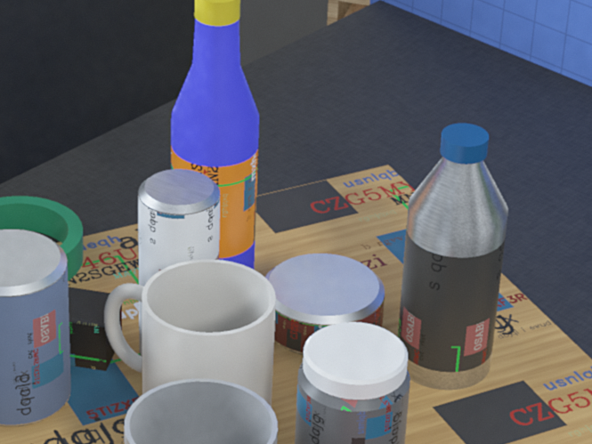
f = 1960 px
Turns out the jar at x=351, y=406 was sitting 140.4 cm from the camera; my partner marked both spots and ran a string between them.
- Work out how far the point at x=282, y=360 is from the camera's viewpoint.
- 161 cm.
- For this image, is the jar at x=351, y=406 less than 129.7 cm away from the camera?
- no
